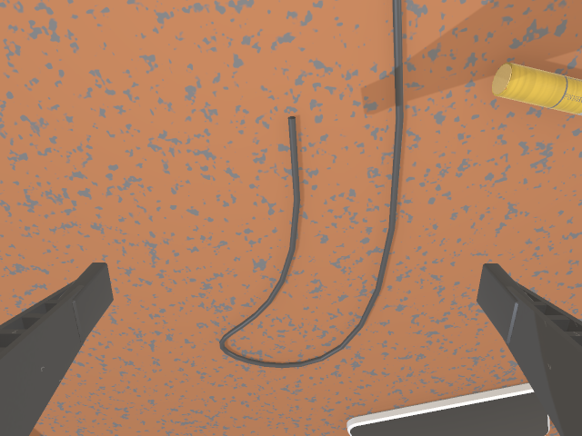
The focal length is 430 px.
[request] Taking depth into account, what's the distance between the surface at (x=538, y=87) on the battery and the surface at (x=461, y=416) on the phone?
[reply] 27.2 cm
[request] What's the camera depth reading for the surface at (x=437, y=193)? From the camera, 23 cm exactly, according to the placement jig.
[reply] 23 cm
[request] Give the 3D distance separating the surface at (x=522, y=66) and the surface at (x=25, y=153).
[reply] 23.5 cm
